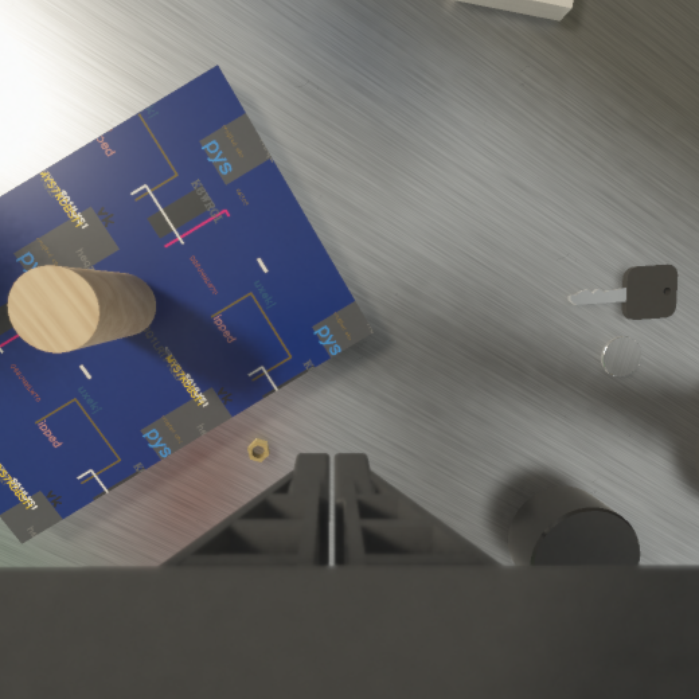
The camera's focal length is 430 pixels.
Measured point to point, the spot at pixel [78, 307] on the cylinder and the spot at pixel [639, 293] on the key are 25cm apart.
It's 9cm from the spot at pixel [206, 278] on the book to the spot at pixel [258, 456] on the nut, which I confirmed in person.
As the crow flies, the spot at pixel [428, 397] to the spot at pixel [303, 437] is 7cm.
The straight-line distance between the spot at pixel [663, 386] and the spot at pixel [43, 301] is 29cm.
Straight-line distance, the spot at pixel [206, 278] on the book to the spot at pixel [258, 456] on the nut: 9cm.
